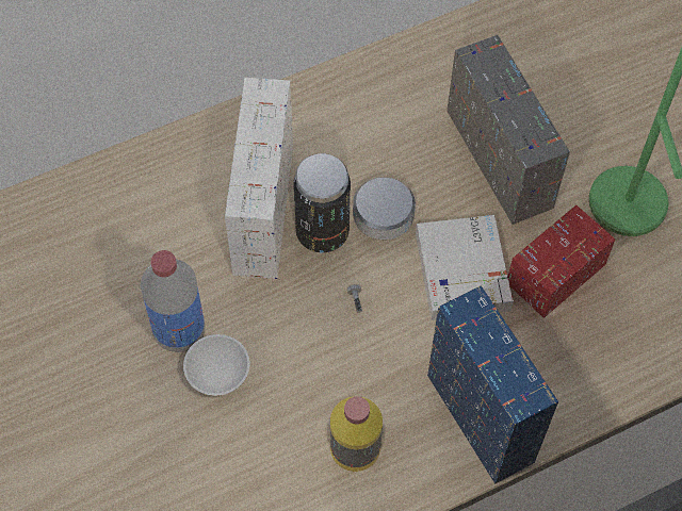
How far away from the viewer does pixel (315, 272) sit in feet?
Pixel (315, 272) has a depth from the camera of 6 feet.

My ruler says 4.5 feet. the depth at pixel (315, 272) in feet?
Relative to the camera, pixel (315, 272) sits at a depth of 4.5 feet.

